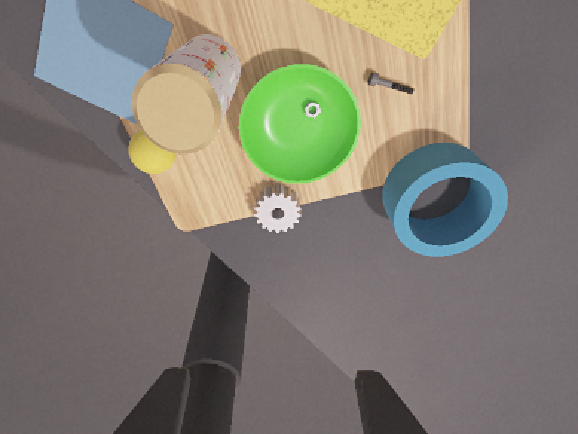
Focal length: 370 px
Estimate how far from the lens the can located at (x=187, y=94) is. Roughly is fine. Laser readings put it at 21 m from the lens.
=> It looks closer to 21 centimetres, so I'd double-check that 21 m.
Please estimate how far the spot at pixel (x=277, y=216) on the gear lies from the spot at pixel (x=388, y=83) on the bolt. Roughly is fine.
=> ~16 centimetres
